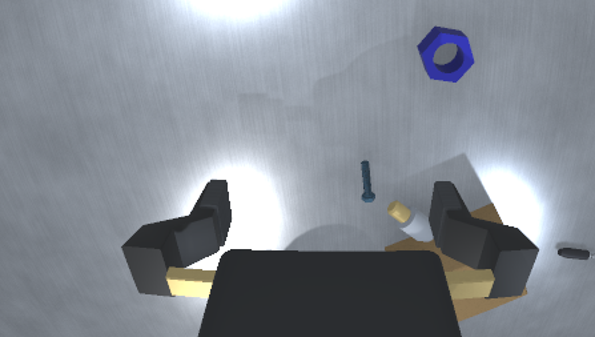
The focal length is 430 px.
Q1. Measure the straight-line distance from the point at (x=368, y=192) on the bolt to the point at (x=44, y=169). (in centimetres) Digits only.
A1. 23

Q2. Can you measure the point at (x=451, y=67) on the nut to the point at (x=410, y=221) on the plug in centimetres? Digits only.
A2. 10

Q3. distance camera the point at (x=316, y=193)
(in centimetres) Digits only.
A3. 28

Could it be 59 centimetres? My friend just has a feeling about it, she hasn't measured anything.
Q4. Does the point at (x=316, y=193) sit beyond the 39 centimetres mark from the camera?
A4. no

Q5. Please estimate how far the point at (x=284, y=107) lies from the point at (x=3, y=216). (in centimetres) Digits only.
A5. 27

